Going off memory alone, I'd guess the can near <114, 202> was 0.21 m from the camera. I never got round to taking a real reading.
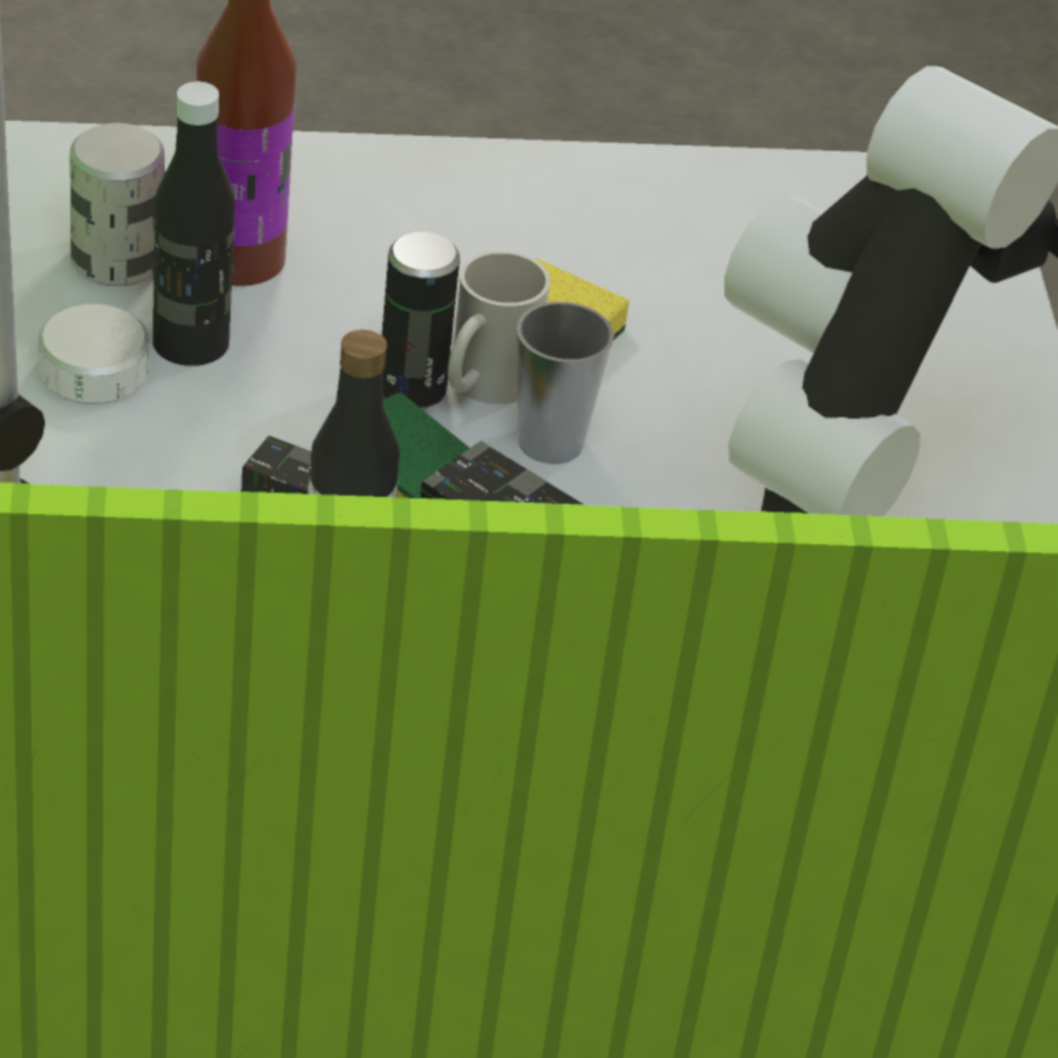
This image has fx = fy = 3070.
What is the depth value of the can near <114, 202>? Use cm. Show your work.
Physical size ≈ 12.6 cm
Edge pixels: (117, 124), (117, 285)
Size in pixels = 285 - 124 = 161 px
Distance = focal length · physical size / size in pixels = 3070 · 12.6 / 161 = 240.3 cm
